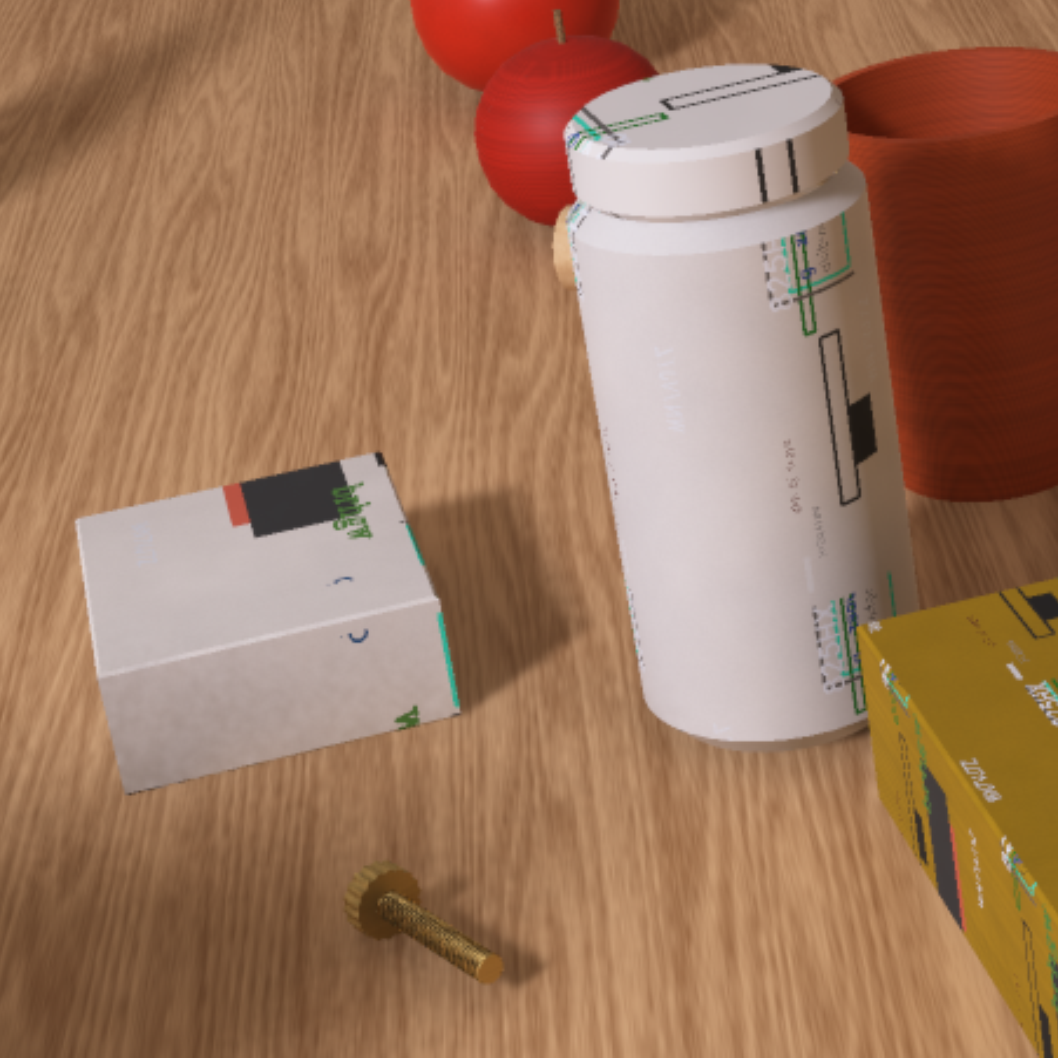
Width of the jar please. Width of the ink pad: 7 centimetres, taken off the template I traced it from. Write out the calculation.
Distance: about 63.5 cm
Opposite edges: (602, 432), (889, 385)
Size in pixels = sqrt((889 - 602)^2 + (432 - 385)^2) = 291 px
Focal length: about 3150 px
Actual size = distance * size in pixels / focal length = 63.5 * 291 / 3150 = 5.9 cm
